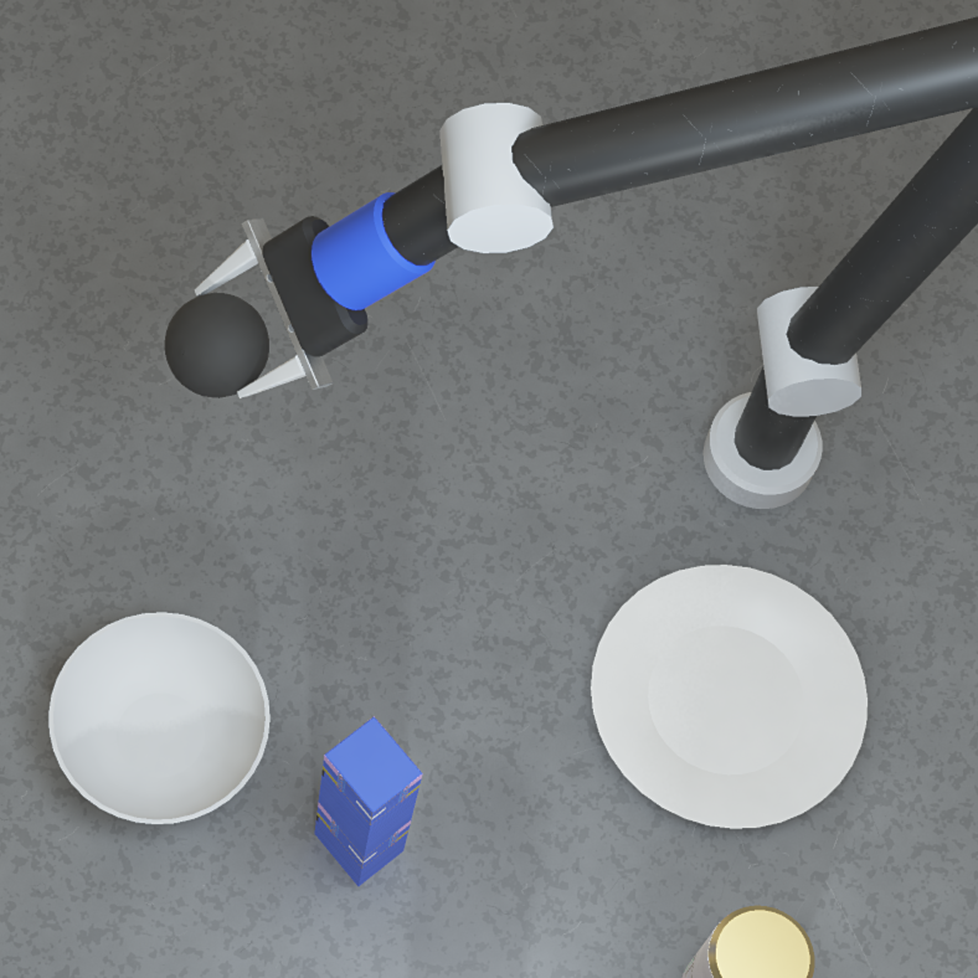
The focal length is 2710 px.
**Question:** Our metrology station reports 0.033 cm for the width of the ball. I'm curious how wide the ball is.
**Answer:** It looks closer to 6 cm, so I'd double-check that 0.033 cm.

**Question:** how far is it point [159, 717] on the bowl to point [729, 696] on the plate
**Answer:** About 39 cm.

